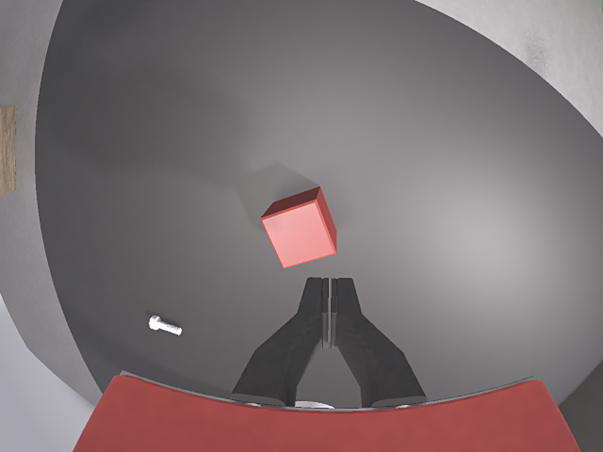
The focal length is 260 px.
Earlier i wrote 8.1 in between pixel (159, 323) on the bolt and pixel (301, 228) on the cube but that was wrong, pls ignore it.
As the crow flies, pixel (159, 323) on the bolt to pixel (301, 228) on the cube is 8.3 in.
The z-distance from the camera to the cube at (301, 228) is 6.1 in.
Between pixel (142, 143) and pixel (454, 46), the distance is 9.8 in.
